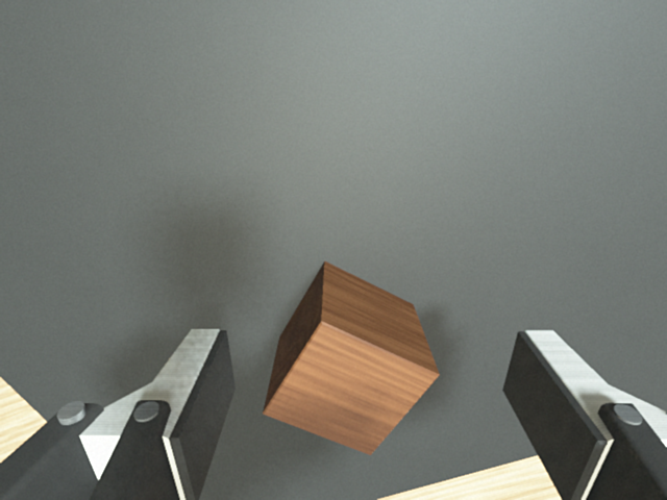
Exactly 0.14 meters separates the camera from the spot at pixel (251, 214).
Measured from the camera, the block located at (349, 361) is 0.114 meters away.
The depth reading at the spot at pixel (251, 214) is 0.14 meters.
